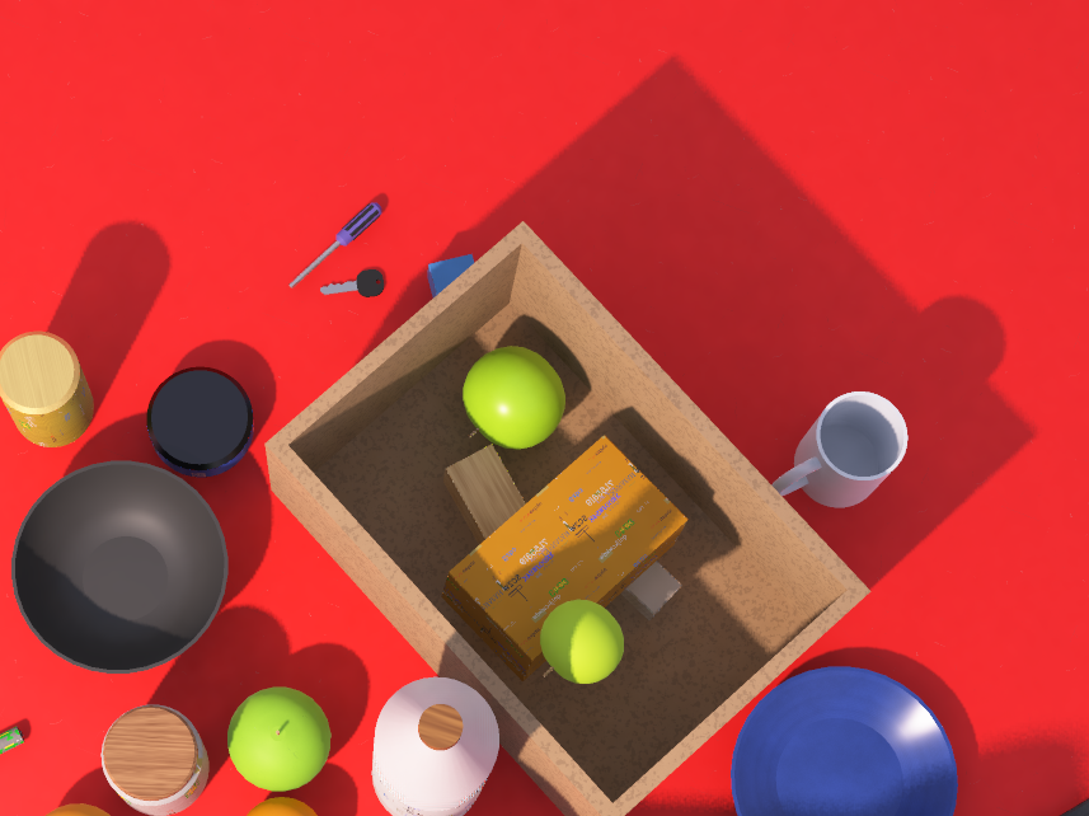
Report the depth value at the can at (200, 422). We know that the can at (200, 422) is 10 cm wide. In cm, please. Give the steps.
Real span ~ 10.0 cm (from the question)
Endpoints: (150, 438), (250, 405)
Apparent span = sqrt((250 - 150)**2 + (438 - 405)**2) = 105 px
Focal length ~ 2650 px
Depth = focal length * real span / apparent span = 2650 * 10.0 / 105 = 252.4 cm
